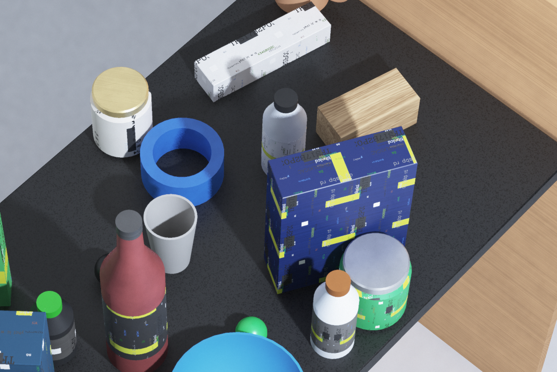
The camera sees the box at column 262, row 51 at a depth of 9 ft.
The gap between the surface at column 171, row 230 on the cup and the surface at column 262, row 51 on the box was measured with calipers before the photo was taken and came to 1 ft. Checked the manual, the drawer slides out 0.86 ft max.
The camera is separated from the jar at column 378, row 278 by 8 ft.
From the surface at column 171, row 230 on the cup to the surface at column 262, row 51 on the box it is 1 ft.
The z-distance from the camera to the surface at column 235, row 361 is 8 ft.
